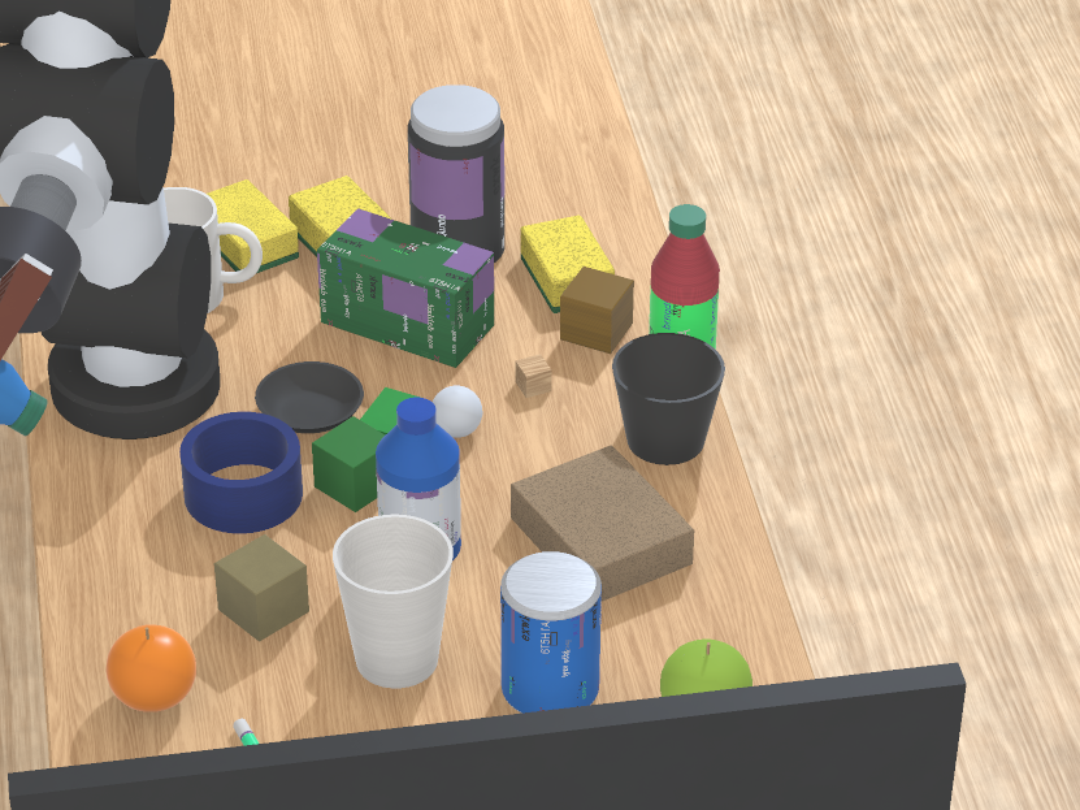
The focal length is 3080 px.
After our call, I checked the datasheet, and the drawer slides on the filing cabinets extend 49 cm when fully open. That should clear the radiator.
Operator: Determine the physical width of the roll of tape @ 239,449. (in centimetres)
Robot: About 9 cm across.
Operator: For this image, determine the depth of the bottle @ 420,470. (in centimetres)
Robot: It's about 236 cm away.
